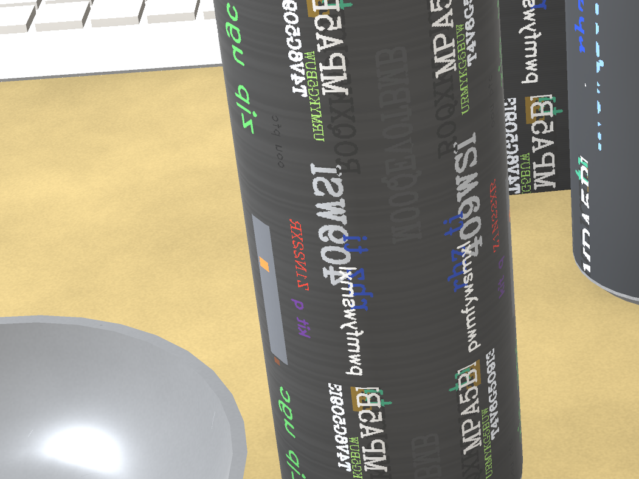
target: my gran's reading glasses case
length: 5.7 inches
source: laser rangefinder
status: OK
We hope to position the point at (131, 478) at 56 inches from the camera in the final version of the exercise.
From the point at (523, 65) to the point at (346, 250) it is 6 inches.
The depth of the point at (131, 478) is 15 inches.
